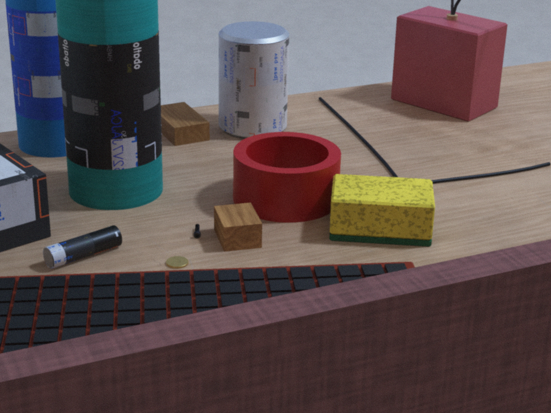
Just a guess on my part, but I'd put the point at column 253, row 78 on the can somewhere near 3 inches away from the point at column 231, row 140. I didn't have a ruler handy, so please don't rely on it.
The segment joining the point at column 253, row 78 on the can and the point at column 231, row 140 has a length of 2.9 inches.
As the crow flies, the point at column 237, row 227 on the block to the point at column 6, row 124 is 80.9 inches.
